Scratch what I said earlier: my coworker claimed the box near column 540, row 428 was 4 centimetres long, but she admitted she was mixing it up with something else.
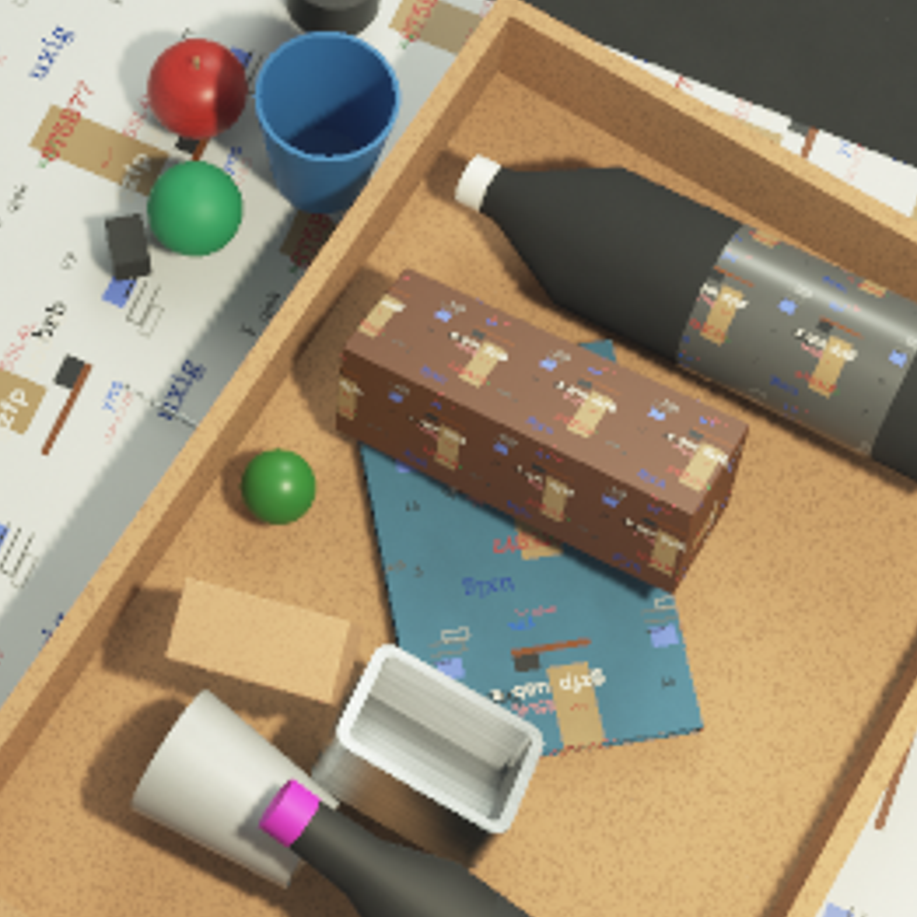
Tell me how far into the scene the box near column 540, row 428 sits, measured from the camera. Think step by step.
Real size ~ 21.3 cm
Opposite edges: (356, 337), (718, 512)
Size in pixels = sqrt((718 - 356)**2 + (512 - 337)**2) = 402 px
Focal length ~ 2450 px
Depth = focal length * real size / size in pixels = 2450 * 21.3 / 402 = 129.8 cm
